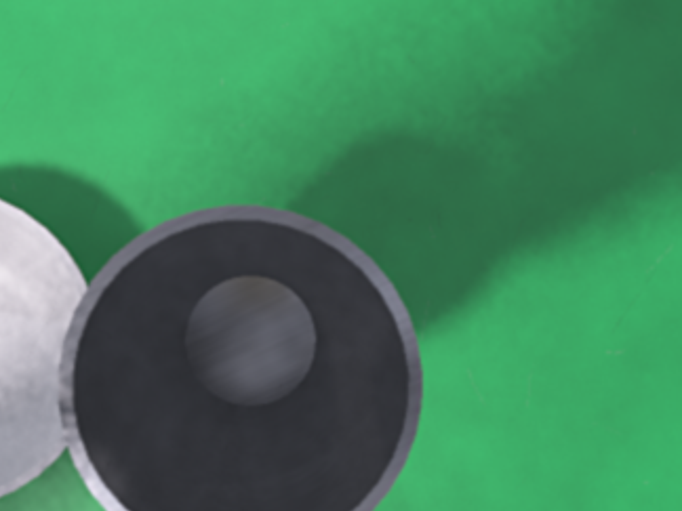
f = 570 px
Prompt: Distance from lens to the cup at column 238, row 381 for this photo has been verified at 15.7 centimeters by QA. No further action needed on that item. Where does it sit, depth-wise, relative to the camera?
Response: 15.7 centimeters

